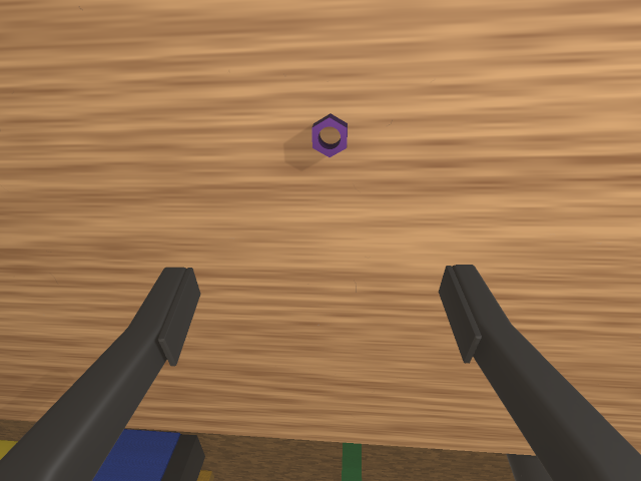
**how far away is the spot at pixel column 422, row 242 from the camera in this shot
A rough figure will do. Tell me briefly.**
Looks like 24 cm.

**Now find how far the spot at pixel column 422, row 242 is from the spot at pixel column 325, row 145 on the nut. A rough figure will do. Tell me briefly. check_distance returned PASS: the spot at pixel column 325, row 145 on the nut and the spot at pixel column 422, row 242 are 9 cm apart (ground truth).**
9 cm, as you mentioned.

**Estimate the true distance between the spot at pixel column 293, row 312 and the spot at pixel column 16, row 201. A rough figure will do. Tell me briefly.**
Straight line: 21 cm.

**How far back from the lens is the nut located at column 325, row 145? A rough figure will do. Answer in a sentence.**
It's 20 cm away.

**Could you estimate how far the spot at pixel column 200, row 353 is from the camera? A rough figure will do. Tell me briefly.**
31 cm from the camera.

